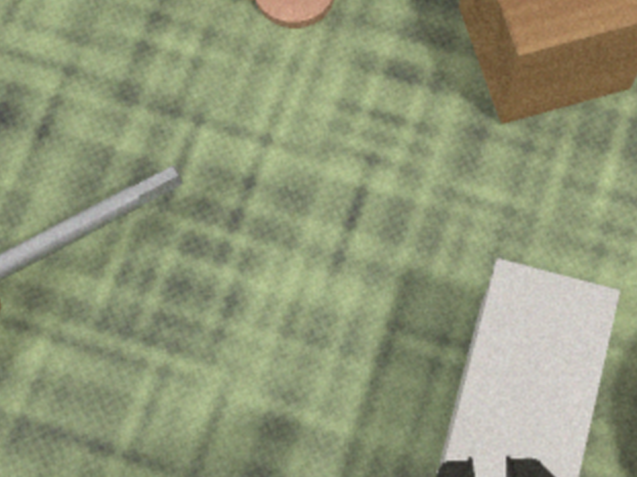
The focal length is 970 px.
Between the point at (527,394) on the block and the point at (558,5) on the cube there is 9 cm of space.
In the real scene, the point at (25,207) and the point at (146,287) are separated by 3.8 cm, point to point.
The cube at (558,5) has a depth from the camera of 21.8 cm.
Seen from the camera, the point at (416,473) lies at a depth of 21.9 cm.
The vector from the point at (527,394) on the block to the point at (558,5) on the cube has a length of 9 cm.
